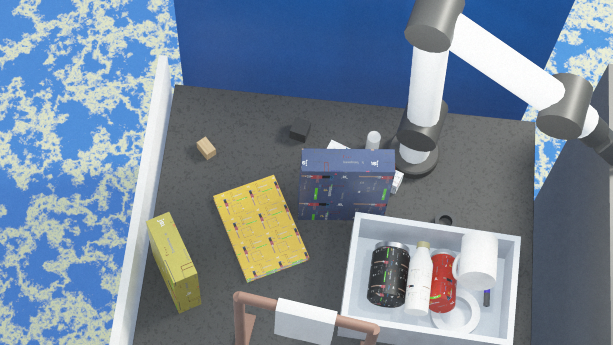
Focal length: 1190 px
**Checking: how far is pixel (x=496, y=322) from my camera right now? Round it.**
2.8 m

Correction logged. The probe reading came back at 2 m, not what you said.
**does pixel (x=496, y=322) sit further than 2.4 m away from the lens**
no

